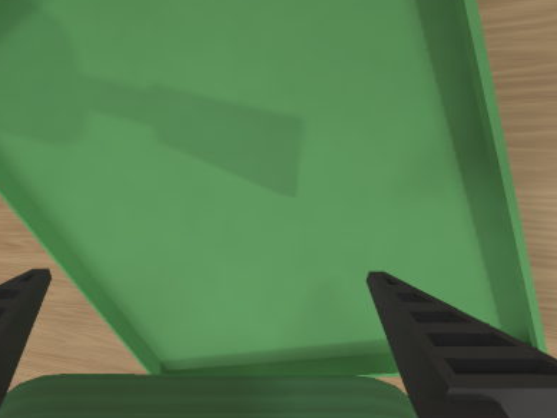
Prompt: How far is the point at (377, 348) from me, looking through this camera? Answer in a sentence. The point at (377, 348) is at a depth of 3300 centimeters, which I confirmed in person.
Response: 3300 centimeters can't be right. It looks like about 19 centimeters.

